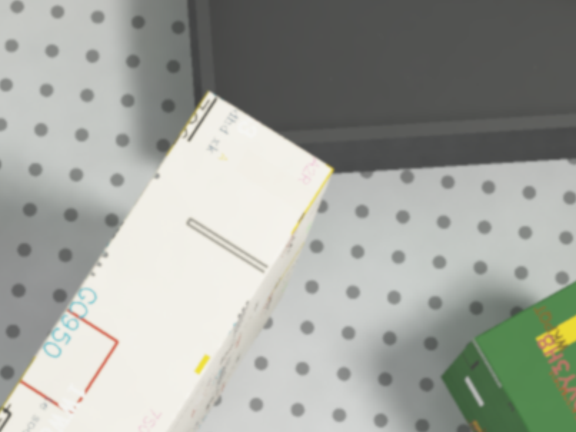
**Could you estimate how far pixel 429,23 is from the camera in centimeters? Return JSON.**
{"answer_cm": 143.3}

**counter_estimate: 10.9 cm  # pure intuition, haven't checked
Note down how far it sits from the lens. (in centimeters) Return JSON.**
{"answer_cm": 143.3}

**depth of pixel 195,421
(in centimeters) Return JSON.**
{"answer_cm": 129.3}

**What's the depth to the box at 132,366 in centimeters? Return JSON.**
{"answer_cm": 109.4}

